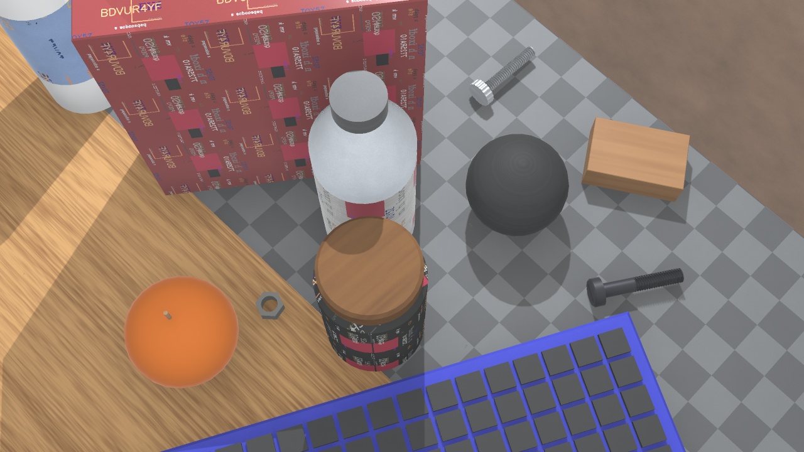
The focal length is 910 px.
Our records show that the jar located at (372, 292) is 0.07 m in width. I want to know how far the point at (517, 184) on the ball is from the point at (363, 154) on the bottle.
0.138 m
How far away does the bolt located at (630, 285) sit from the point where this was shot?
0.672 m
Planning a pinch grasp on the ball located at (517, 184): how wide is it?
0.074 m
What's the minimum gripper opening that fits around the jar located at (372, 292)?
0.07 m
